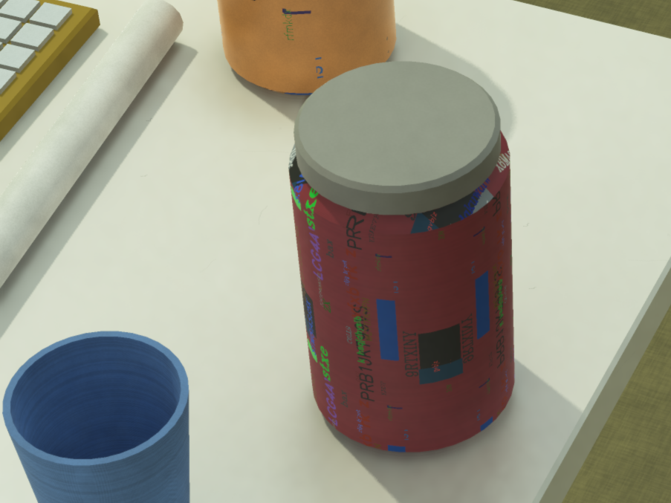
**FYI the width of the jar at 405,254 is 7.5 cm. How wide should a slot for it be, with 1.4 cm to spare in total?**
It works out to 8.9 cm.

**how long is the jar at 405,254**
14.4 cm.

